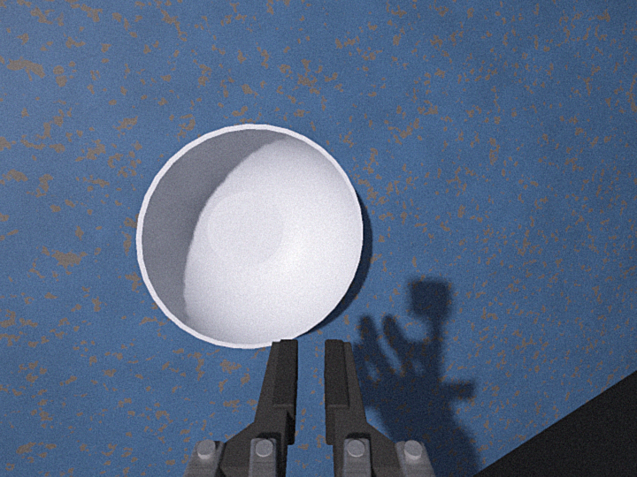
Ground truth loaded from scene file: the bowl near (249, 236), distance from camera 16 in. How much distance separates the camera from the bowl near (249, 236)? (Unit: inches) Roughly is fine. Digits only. 16
